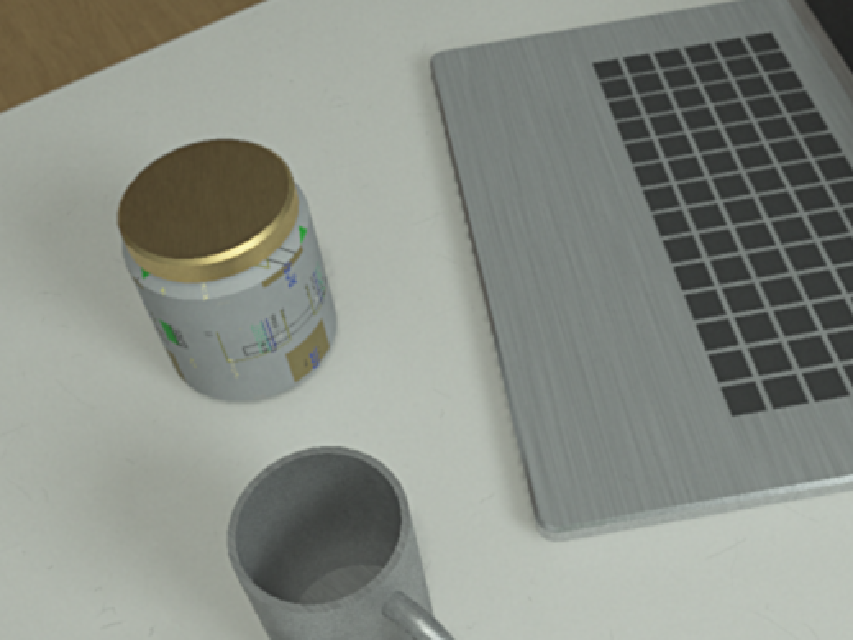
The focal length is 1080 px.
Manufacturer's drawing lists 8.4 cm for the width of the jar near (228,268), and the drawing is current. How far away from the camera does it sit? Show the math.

Actual size ≈ 8.4 cm (your figure)
Edge pixels: (146, 308), (314, 230)
Apparent size = √((314 - 146)² + (308 - 230)²) = 185 px
Distance = focal length × actual size / apparent size = 1080 × 8.4 / 185 = 49.0 cm
